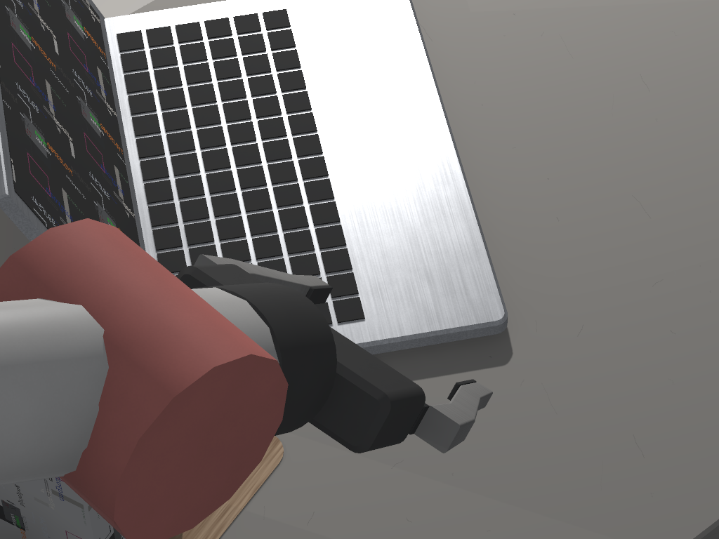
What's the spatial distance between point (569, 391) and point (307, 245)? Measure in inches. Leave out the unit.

7.1

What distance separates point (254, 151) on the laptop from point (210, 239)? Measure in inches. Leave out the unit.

3

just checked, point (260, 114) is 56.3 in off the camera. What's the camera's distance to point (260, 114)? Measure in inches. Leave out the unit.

56.3

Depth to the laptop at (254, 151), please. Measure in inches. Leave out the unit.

55.5

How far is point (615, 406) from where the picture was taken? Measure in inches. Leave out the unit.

51.1

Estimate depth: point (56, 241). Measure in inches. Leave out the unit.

33.9

